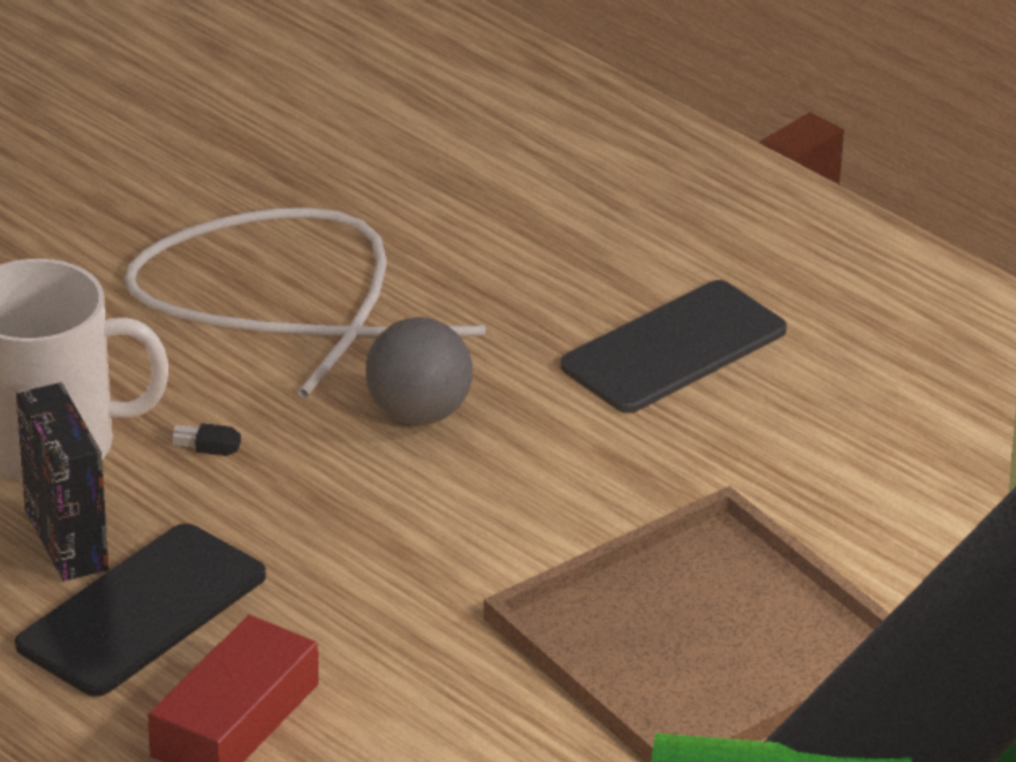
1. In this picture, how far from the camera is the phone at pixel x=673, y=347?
2.47 metres
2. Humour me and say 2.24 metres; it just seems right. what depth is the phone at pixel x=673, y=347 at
2.47 metres
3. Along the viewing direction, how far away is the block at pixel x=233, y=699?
2.15 metres
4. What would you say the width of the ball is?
0.06 metres
